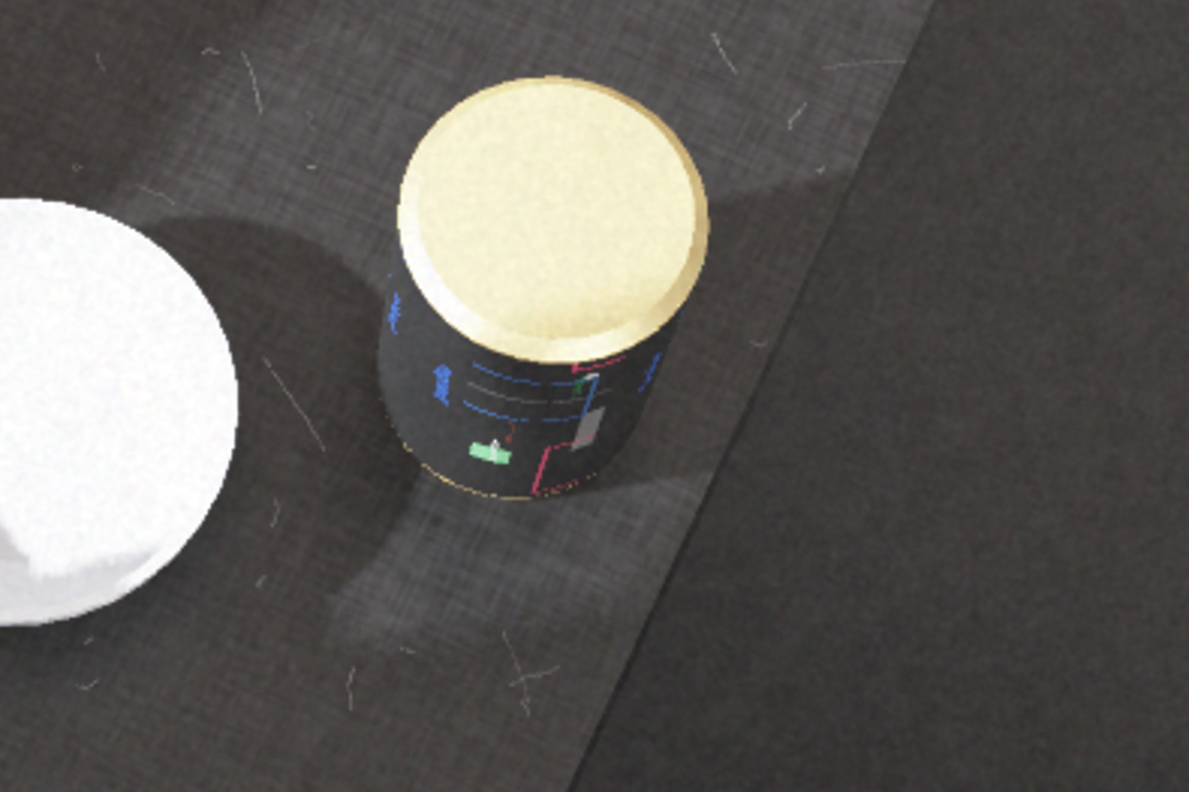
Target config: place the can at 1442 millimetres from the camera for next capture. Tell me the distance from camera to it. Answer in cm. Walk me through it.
Actual size ≈ 6.9 cm
Edge pixels: (396, 241), (673, 334)
Size in the image = √((673 - 396)² + (334 - 241)²) = 292 px
Focal length ≈ 2780 px
Depth = focal length × actual size / size in the image = 2780 × 6.9 / 292 = 65.7 cm
